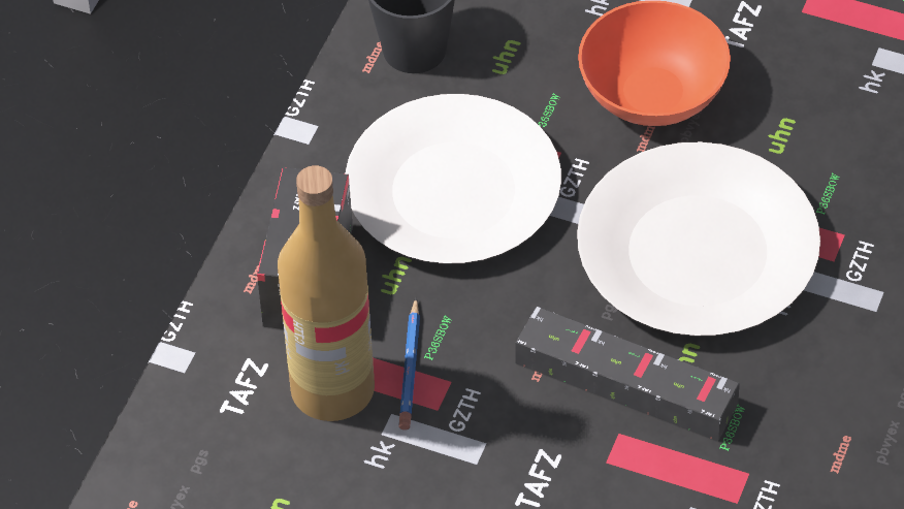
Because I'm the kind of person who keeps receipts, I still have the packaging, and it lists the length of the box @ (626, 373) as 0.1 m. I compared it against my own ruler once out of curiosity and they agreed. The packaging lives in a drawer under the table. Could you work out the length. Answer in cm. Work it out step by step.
True size = 10.0 cm (from the question)
So the length is 10.0 cm.
